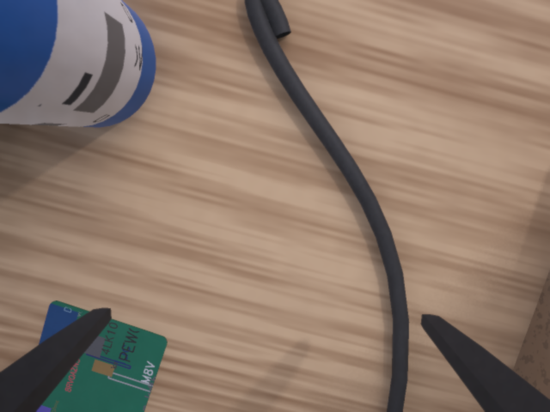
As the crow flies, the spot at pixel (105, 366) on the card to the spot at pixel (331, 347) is 10.2 centimeters.
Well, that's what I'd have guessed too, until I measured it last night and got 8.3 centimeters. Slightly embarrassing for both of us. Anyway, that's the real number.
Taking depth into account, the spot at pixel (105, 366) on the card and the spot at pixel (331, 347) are 8.3 centimeters apart.
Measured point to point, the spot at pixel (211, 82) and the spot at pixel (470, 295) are 11.4 centimeters apart.
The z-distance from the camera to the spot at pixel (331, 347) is 13.8 centimeters.
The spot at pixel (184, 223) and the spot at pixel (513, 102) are 11.4 centimeters apart.
